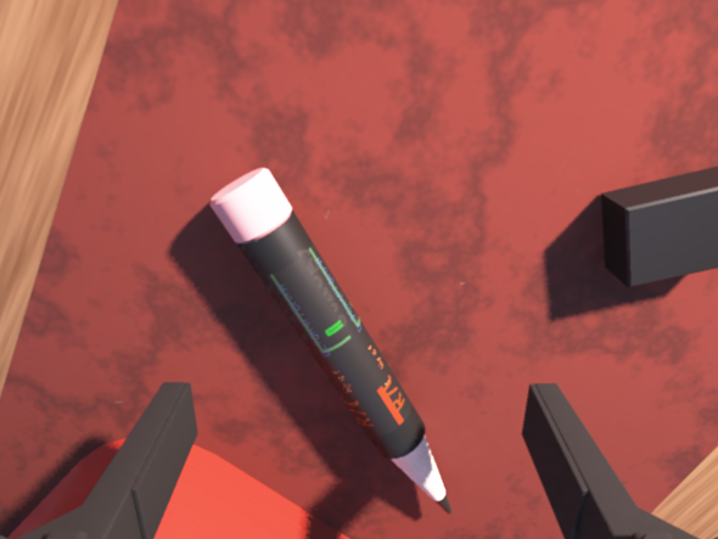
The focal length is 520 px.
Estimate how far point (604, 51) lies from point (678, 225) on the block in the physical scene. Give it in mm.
49

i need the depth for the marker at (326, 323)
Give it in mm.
142

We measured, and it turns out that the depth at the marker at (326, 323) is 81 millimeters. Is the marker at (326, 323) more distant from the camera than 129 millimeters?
No

